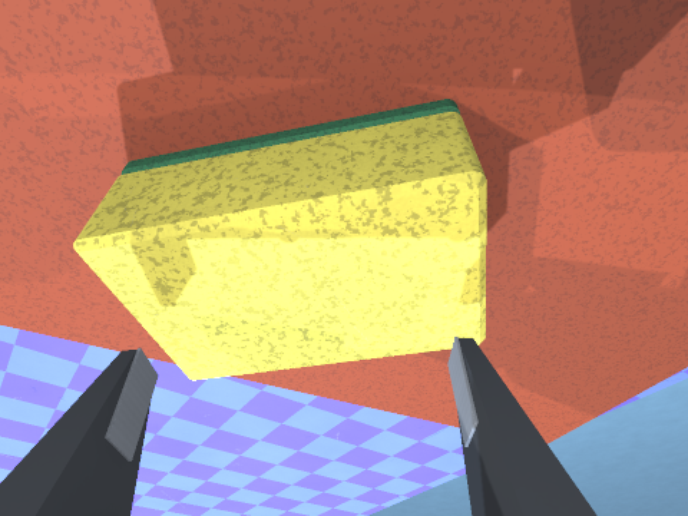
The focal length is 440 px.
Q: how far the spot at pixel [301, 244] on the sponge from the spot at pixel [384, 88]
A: 46mm
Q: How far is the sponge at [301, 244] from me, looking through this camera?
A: 98mm
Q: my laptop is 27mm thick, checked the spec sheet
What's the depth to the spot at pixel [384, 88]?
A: 110mm
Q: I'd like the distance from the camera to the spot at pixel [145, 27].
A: 101mm
